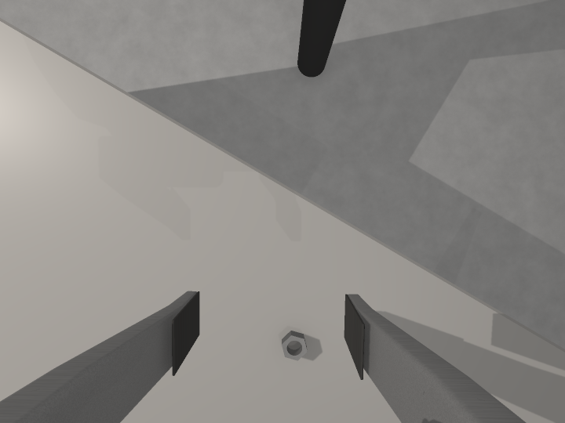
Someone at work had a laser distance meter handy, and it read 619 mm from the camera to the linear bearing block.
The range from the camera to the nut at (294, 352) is 226 mm.
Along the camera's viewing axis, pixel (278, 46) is 1030 mm out.
